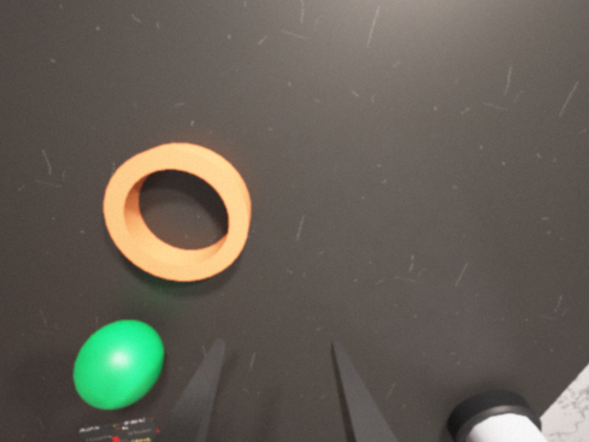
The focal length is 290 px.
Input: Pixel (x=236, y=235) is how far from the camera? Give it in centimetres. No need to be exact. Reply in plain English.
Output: The distance between the lens and pixel (x=236, y=235) is 22 cm.
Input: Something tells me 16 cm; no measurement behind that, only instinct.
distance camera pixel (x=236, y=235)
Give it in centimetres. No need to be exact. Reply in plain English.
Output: The z-distance from the camera to pixel (x=236, y=235) is 22 cm.
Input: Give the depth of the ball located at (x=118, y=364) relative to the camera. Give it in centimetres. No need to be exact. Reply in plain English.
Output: The ball located at (x=118, y=364) has a depth from the camera of 22 cm.
